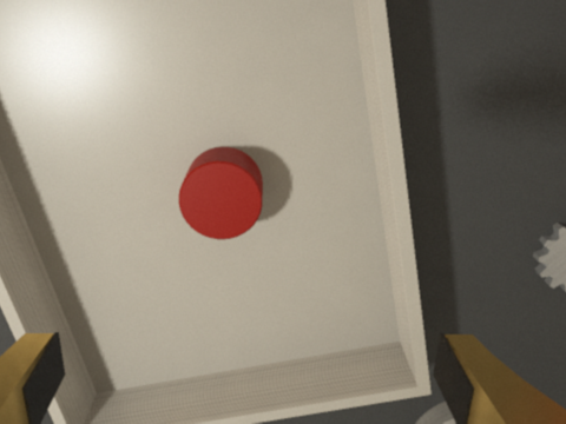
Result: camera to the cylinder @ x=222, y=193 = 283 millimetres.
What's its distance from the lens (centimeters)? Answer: 28.3
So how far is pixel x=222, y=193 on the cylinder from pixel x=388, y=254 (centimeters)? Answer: 11.6
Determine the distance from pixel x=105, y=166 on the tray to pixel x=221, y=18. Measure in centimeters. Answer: 10.8
